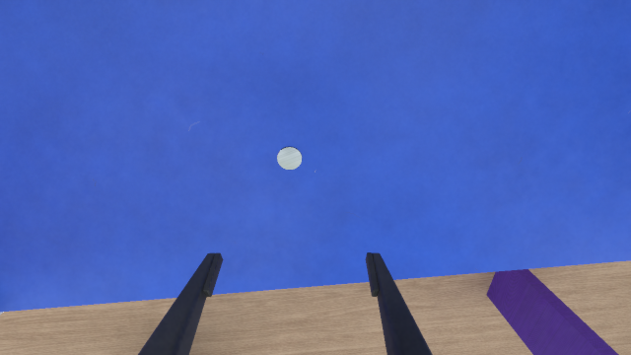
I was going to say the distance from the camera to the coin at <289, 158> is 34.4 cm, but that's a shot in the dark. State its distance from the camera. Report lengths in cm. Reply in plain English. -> About 20.9 cm from the camera.
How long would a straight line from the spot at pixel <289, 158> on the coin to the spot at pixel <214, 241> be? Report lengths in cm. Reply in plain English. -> 11 cm
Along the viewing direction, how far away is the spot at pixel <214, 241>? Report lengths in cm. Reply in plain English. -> The depth is 24.3 cm.
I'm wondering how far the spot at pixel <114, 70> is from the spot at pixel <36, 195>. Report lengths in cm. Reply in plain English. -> That's roughly 12.9 cm.
